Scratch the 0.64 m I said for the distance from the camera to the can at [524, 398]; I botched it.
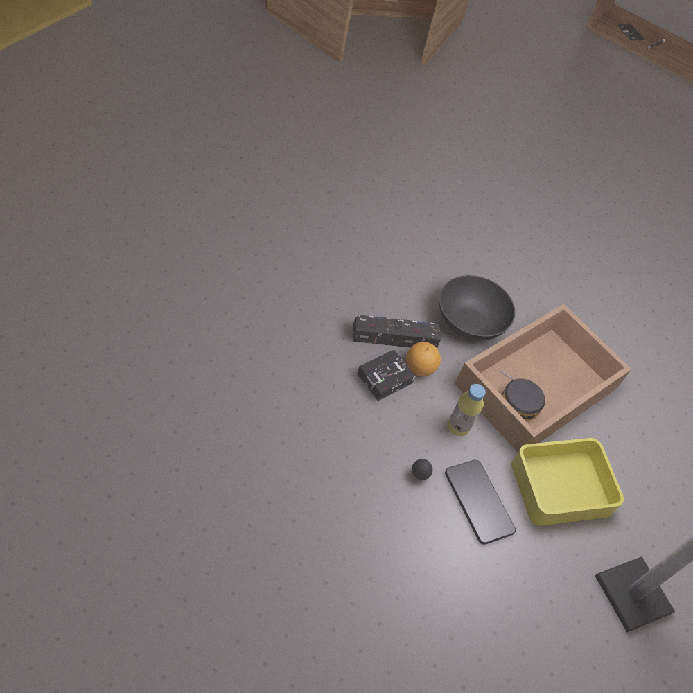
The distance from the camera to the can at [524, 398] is 1.65 m.
